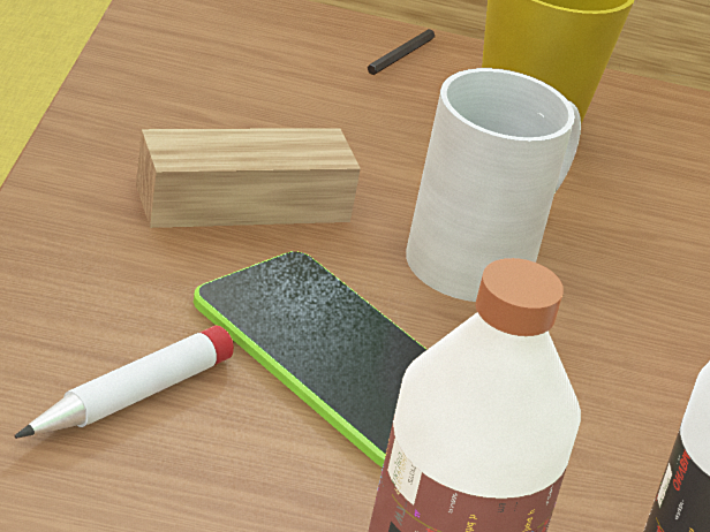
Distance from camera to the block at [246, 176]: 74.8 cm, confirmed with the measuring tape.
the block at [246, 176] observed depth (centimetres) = 74.8
